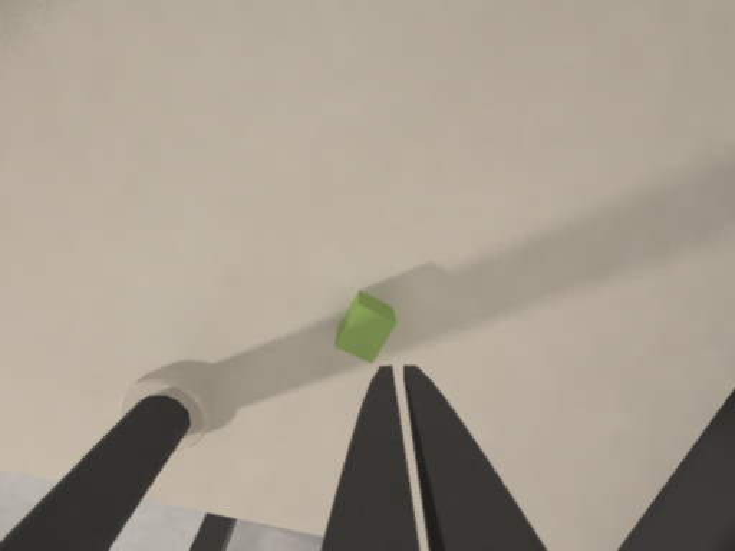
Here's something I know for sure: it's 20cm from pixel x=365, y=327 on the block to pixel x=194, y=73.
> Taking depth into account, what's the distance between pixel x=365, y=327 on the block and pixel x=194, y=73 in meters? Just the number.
0.2
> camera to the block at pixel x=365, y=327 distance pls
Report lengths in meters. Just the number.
0.229
